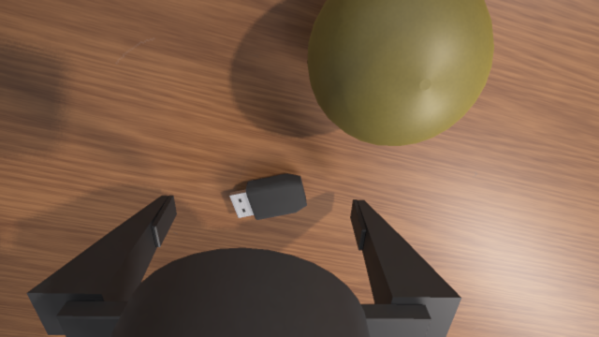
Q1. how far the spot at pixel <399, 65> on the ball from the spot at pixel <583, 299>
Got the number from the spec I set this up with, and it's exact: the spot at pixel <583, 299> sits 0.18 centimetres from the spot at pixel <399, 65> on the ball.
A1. Roughly 24.3 centimetres. The 0.18 centimetres figure must have the wrong number or unit.

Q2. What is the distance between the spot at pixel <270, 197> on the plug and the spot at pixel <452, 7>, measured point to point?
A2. 10.6 centimetres

